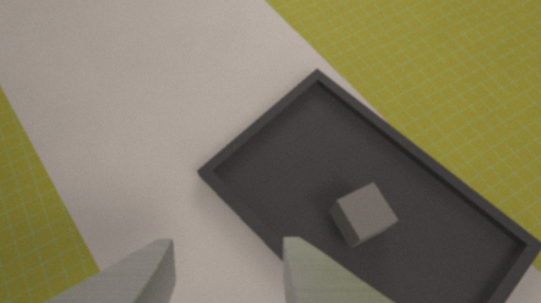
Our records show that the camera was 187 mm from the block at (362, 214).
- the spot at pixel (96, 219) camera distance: 206 mm
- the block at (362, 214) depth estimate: 187 mm
